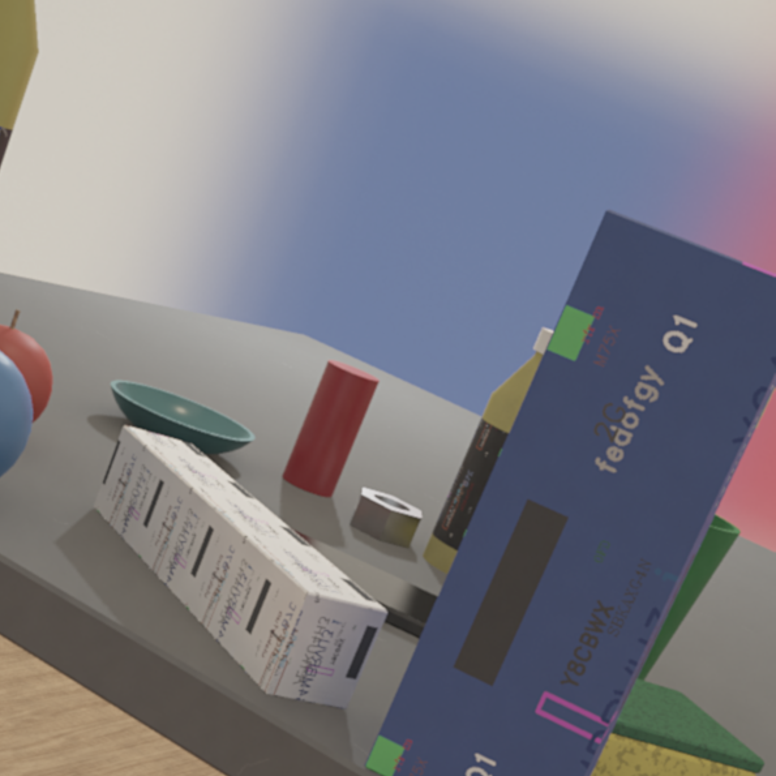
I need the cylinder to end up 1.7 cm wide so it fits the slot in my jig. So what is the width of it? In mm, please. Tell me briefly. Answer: The width of the cylinder is 34 millimetres.
